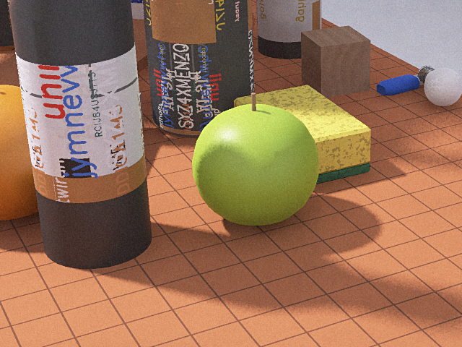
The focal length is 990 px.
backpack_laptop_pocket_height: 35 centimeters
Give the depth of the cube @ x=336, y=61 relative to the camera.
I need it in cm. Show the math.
True span ≈ 5.5 cm
Endpoints: (301, 61), (369, 61)
Span in pixels = 369 - 301 = 68 px
Depth = focal length · true span / span in pixels = 990 · 5.5 / 68 = 80.1 cm
